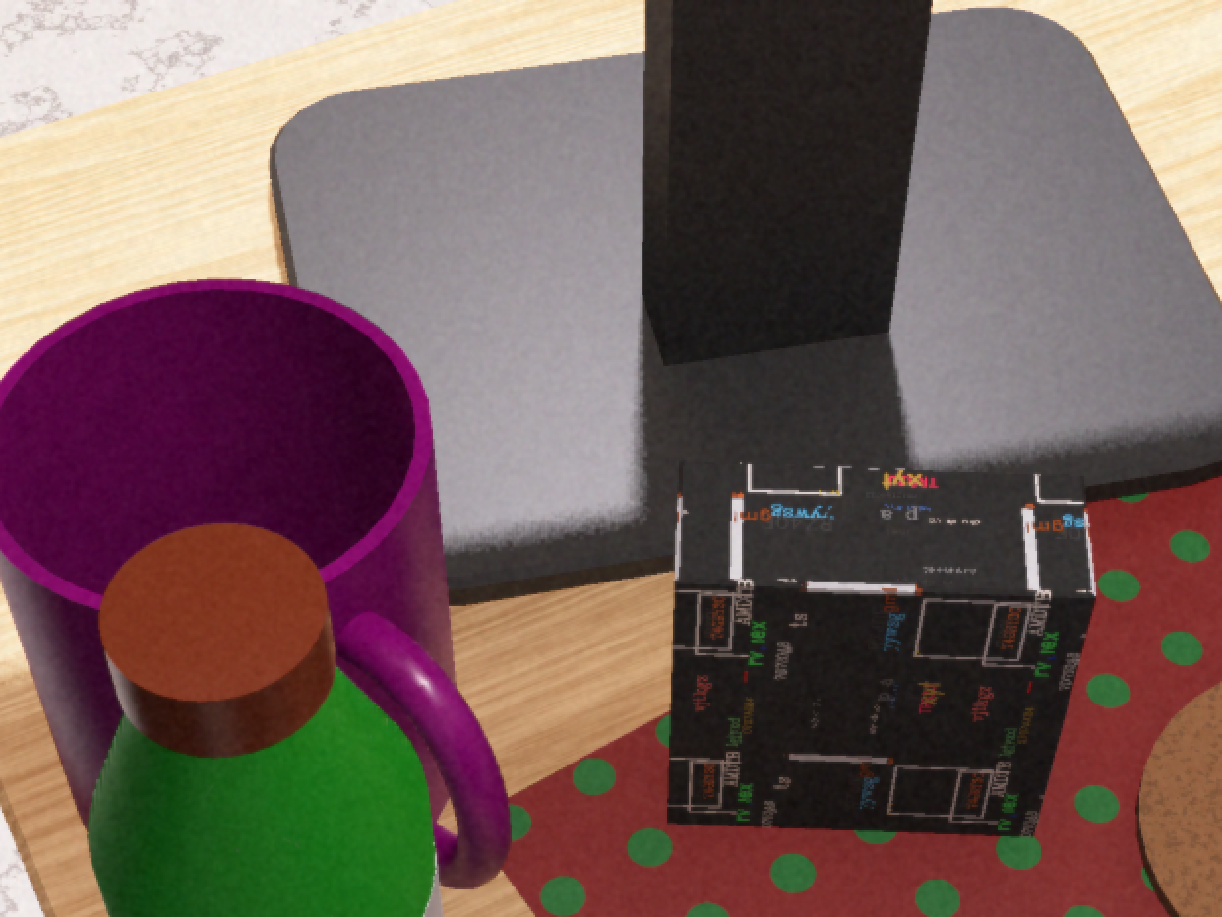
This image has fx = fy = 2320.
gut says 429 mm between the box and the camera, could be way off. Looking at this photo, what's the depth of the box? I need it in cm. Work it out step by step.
Actual span ≈ 7.5 cm
Opposite edges: (674, 643), (1079, 657)
Apparent span = √((1079 - 674)² + (657 - 643)²) = 405 px
Distance from the camera = focal length · actual span / apparent span = 2320 · 7.5 / 405 = 43.0 cm
